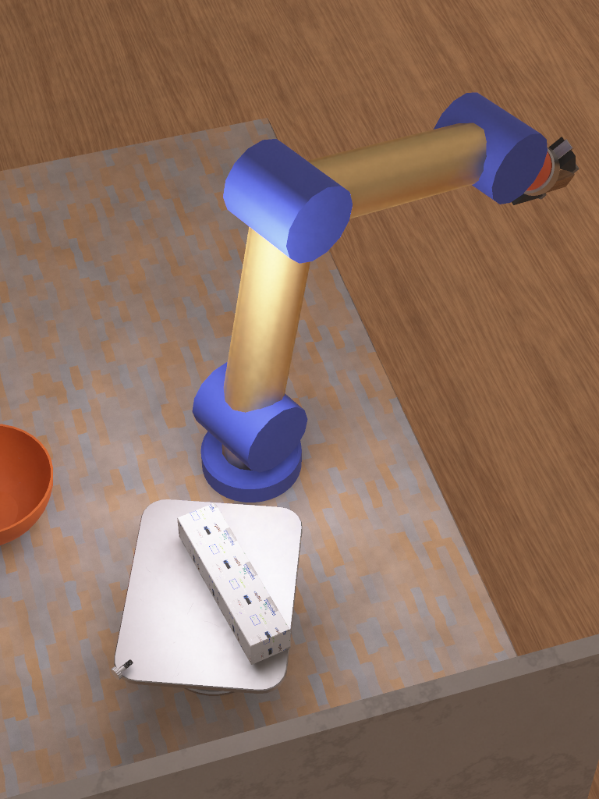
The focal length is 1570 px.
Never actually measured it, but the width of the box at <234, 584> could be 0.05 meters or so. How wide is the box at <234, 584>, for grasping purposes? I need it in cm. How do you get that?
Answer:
Depth ≈ 170.8 cm
Edge pixels: (212, 594), (254, 570)
Apparent size = sqrt((254 - 212)^2 + (594 - 570)^2) = 48 px
Actual size = depth * apparent size / focal length = 170.8 * 48 / 1570 = 5.2 cm
